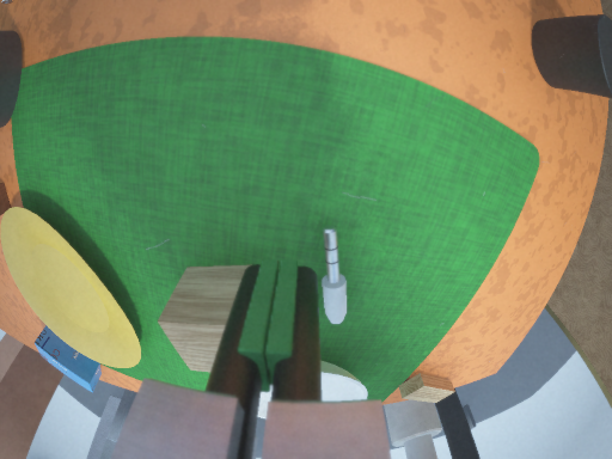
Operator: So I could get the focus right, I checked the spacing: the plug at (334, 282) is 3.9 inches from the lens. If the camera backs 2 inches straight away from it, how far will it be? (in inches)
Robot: 5.9
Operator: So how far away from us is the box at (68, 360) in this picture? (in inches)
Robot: 5.4
